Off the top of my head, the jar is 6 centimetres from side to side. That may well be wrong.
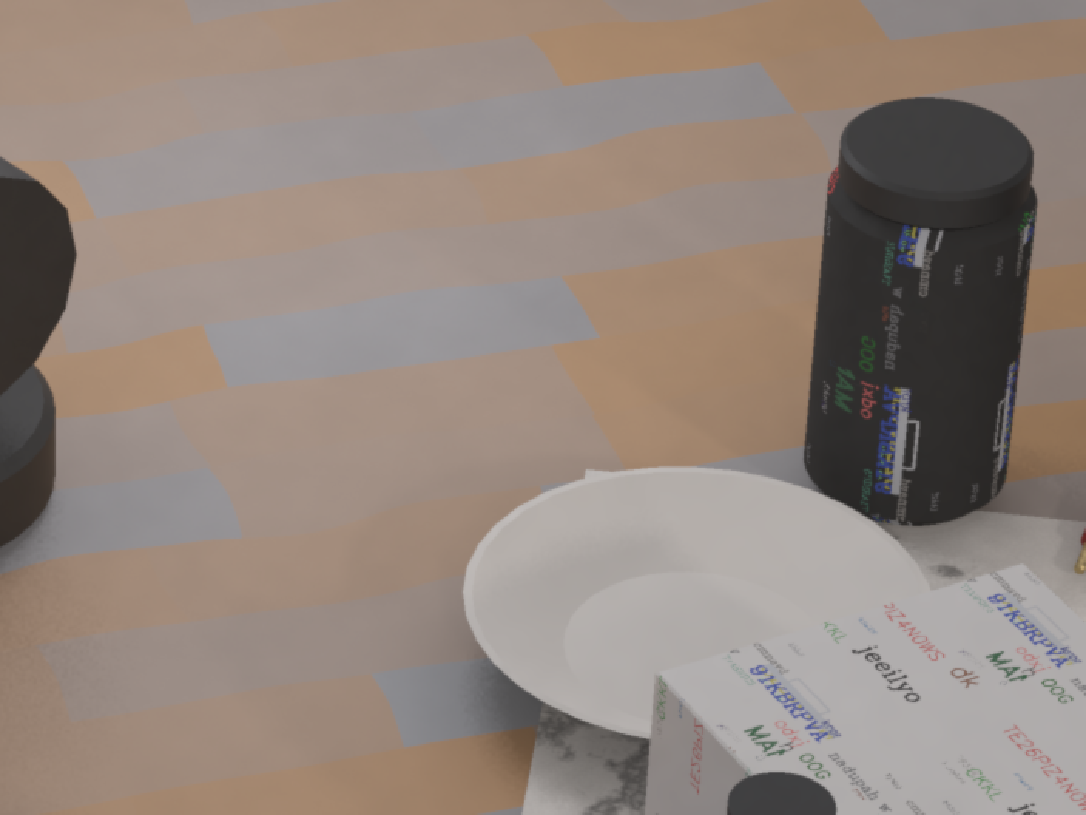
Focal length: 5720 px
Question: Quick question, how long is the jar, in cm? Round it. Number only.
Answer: 15

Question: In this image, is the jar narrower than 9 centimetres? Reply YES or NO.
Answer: YES.

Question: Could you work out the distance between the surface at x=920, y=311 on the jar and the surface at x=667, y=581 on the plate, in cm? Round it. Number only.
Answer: 13

